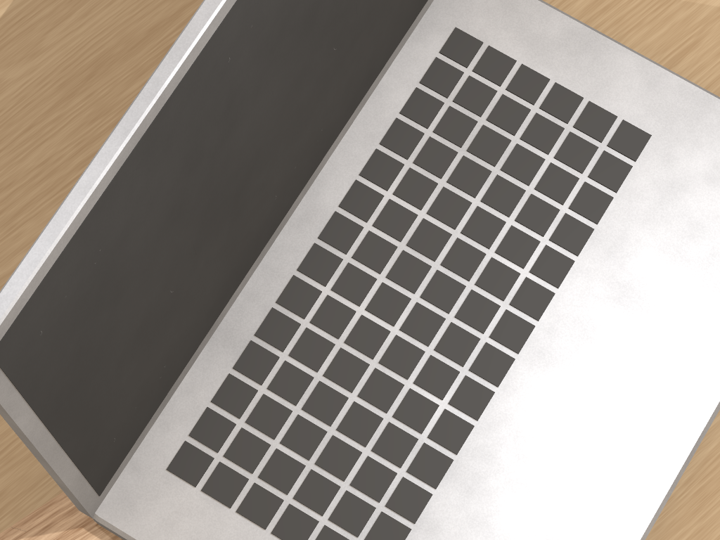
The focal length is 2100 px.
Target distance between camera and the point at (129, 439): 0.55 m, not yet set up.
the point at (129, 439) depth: 0.96 m
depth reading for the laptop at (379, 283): 1 m
